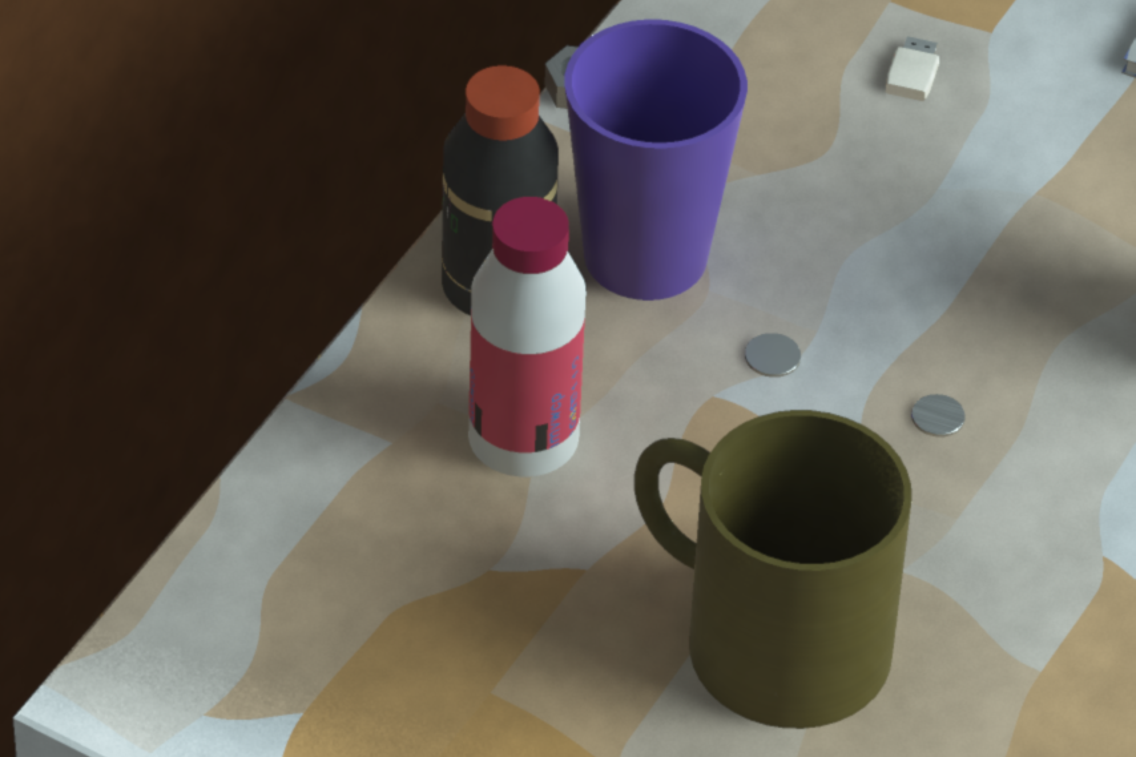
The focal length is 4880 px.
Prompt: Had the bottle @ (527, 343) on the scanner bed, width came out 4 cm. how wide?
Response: 4 cm

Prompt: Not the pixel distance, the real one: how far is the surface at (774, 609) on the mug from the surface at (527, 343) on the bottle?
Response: Straight line: 14 cm.

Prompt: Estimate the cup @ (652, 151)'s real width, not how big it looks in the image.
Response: 6 cm wide.

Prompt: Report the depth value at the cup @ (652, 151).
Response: That's 178 cm.

